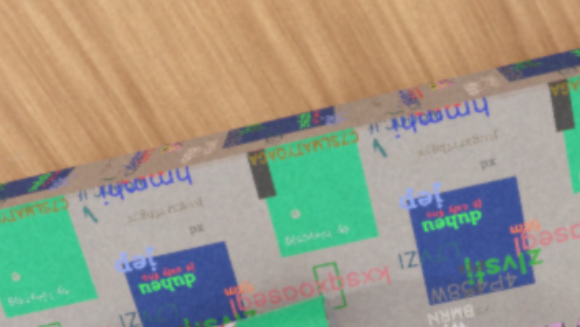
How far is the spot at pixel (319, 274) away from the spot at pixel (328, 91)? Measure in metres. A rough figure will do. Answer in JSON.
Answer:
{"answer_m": 0.04}
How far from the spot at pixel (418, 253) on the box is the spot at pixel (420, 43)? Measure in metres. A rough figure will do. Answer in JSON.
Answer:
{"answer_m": 0.04}
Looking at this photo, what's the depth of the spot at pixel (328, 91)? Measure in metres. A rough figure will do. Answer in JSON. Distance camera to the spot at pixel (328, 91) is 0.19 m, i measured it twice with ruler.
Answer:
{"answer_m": 0.19}
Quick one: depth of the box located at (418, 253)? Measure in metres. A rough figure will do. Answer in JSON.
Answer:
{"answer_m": 0.18}
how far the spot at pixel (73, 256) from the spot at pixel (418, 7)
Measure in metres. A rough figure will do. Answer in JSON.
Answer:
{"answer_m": 0.09}
